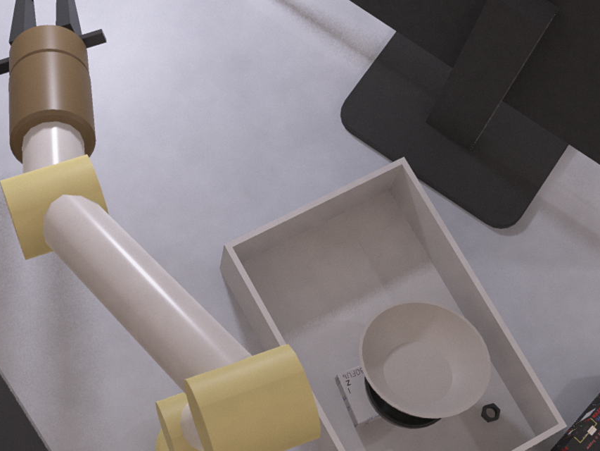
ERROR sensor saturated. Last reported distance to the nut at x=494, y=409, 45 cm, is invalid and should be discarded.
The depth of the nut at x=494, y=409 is 125.9 cm.
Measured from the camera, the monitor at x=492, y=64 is 118.7 cm away.
